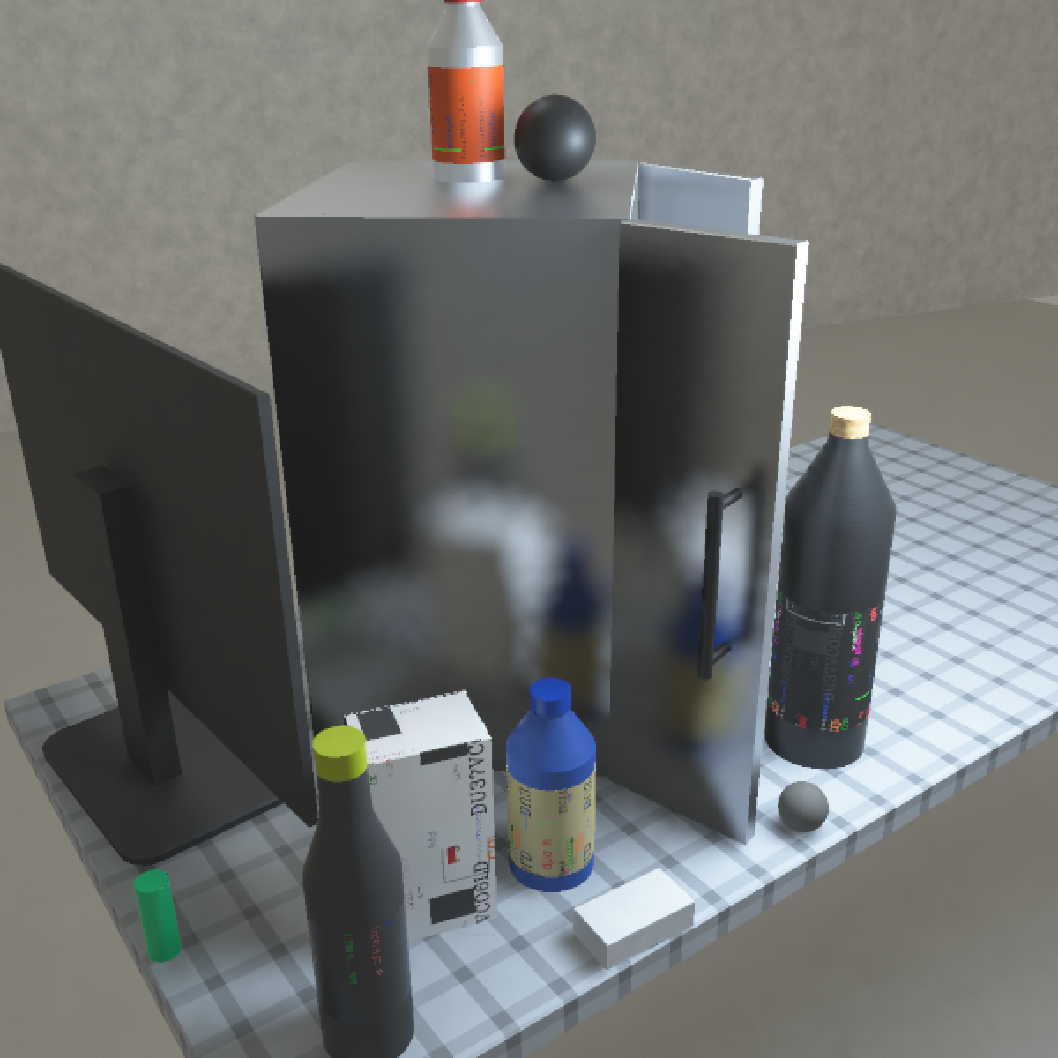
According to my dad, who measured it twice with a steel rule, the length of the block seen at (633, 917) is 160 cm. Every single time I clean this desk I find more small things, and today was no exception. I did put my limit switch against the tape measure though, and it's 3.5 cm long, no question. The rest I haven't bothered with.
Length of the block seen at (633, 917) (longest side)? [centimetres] 160 cm can't be right. It looks like about 8.2 cm.
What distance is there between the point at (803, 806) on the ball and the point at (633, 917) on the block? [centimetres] 17.9 cm
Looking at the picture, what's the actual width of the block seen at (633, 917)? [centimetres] 4.5 cm
